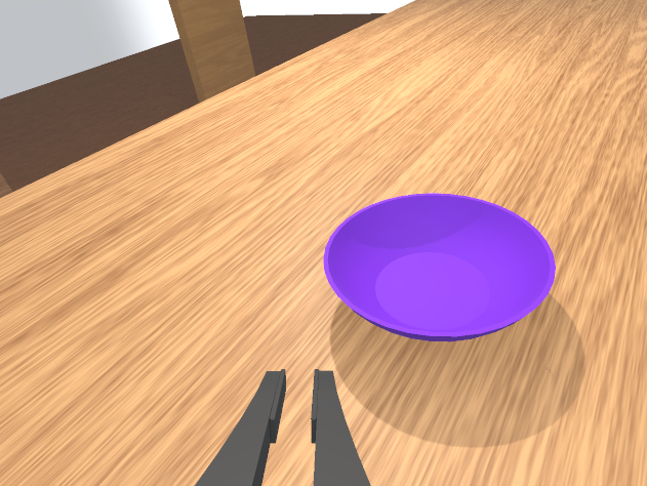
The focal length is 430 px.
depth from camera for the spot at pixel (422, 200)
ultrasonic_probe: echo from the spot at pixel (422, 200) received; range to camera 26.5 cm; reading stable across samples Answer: The camera is 26.5 cm from the spot at pixel (422, 200).
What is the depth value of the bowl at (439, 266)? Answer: Depth: 25 cm.
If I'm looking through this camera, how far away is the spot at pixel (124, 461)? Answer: The camera is 18.2 cm from the spot at pixel (124, 461).
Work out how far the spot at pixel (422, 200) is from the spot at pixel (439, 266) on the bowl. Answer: It comes to 4.3 cm.
